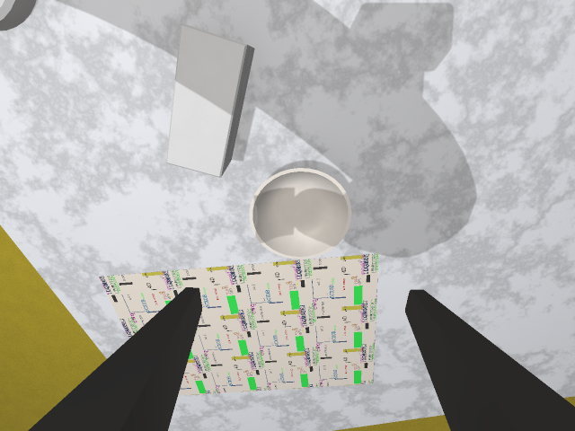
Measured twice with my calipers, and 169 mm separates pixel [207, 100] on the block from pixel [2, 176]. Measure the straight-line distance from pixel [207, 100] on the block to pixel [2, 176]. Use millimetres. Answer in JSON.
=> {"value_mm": 169}
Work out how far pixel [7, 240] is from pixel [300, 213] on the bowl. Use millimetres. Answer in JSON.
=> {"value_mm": 1043}
